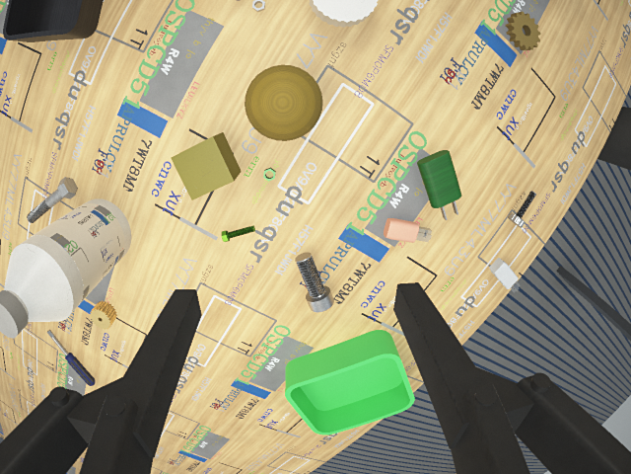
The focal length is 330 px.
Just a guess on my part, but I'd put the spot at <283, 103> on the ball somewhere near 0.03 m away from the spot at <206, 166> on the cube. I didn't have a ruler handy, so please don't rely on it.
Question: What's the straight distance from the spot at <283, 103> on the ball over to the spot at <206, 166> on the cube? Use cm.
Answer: about 7.6 cm

